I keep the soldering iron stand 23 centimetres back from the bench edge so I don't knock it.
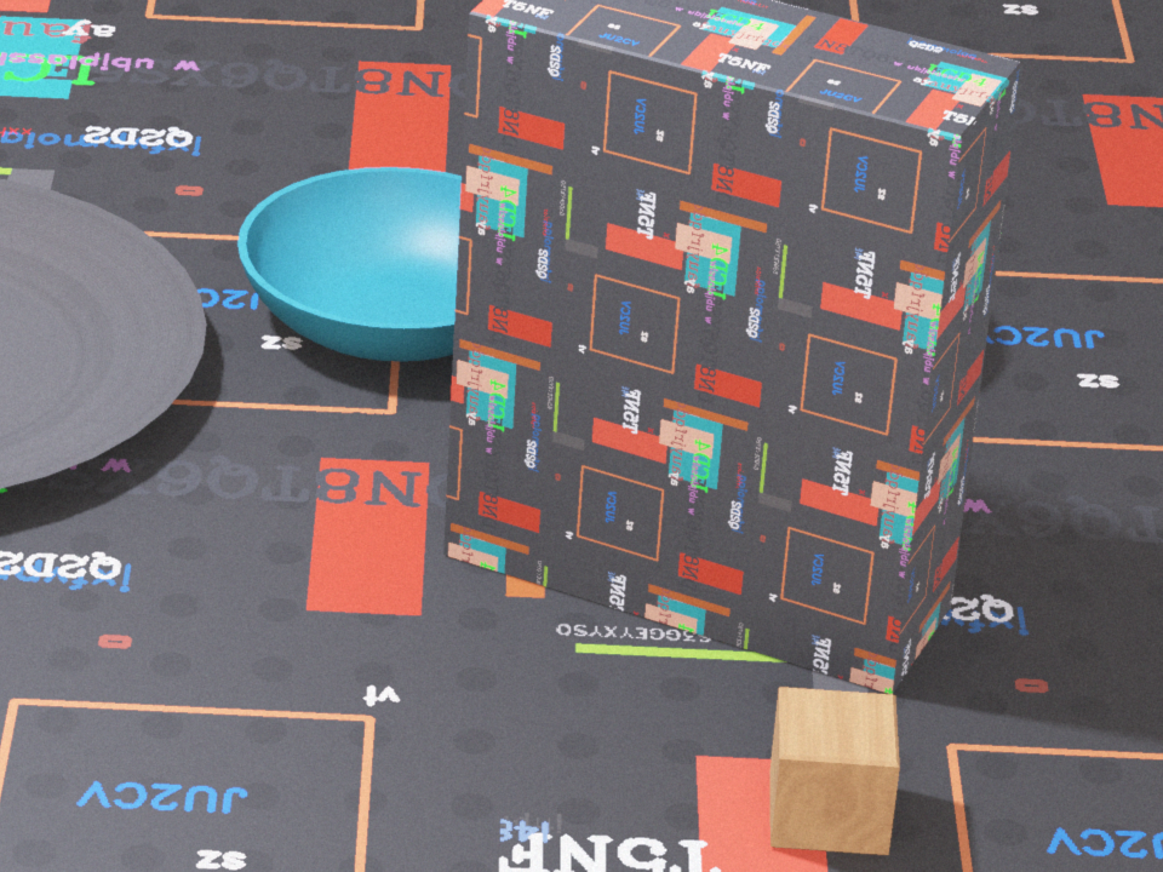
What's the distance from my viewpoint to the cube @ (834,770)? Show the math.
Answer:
True size: about 3.8 cm
Edges: (771, 766), (898, 775)
Size in the image = sqrt((898 - 771)^2 + (775 - 766)^2) = 127 px
Focal length: about 3950 px
Depth = focal length * true size / size in the image = 3950 * 3.8 / 127 = 118.2 cm
